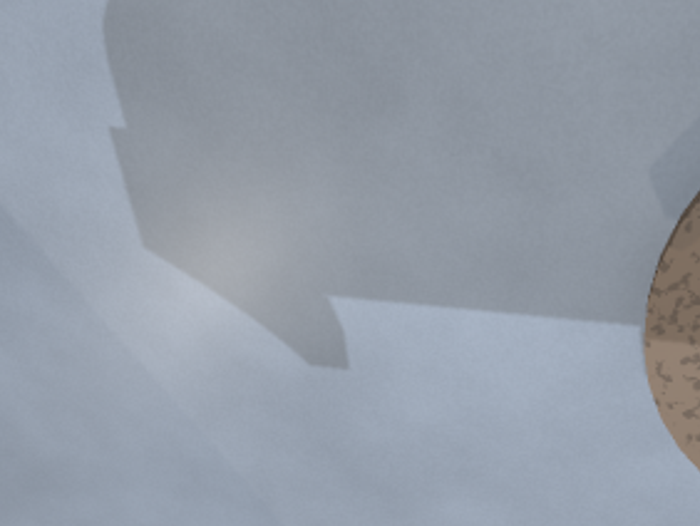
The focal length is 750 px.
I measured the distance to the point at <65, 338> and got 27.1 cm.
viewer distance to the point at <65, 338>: 27.1 cm
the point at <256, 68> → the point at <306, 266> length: 5.4 cm
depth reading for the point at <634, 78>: 15.8 cm
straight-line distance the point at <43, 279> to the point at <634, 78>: 19 cm
